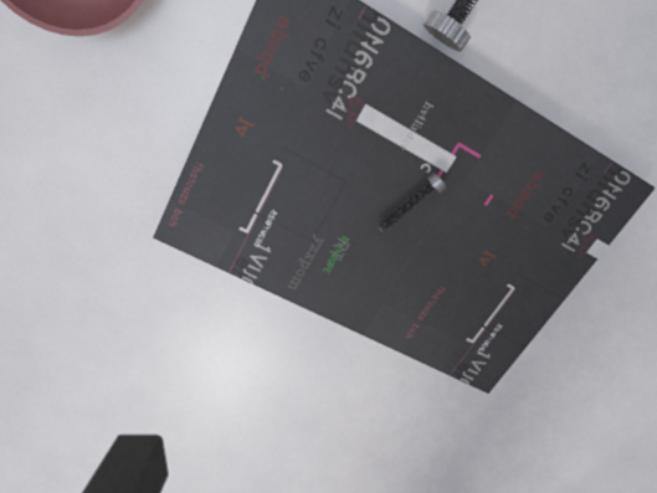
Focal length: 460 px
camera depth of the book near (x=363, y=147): 25 centimetres
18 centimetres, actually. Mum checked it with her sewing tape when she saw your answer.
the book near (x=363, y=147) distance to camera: 18 centimetres
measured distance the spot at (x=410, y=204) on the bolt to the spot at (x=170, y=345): 13 centimetres
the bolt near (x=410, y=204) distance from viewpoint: 18 centimetres
